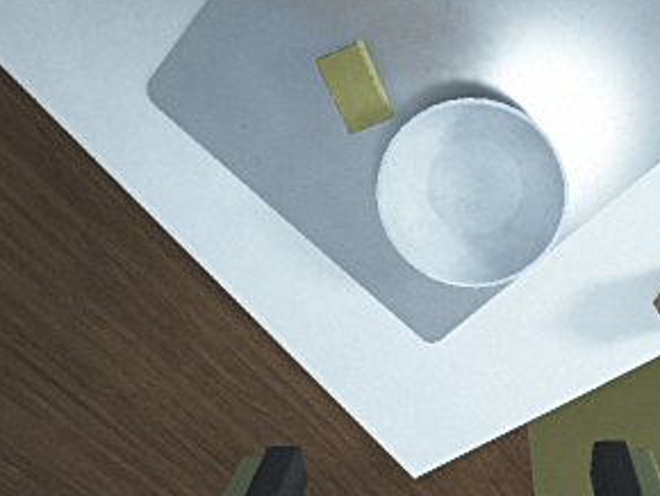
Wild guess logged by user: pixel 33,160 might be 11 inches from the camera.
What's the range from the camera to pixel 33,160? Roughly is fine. 49 inches
